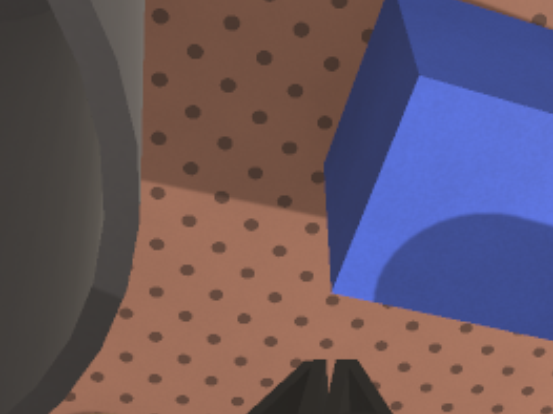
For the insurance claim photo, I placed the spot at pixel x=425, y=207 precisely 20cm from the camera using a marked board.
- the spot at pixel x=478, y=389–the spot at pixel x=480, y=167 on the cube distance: 14.4cm
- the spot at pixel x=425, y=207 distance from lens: 20cm
